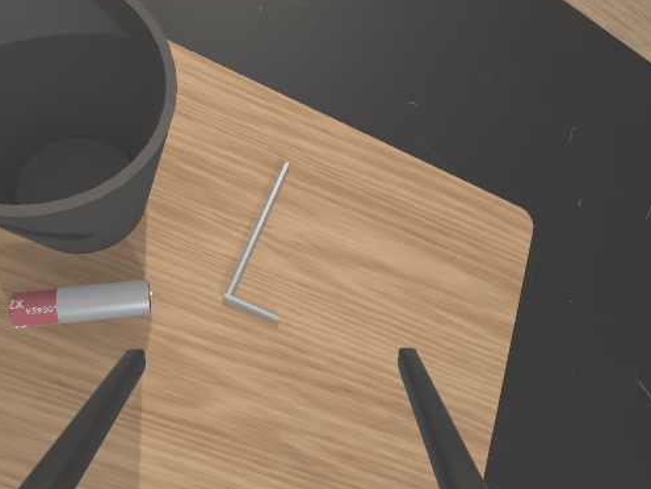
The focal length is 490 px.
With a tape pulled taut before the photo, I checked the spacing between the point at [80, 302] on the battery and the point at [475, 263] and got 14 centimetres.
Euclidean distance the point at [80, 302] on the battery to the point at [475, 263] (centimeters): 14
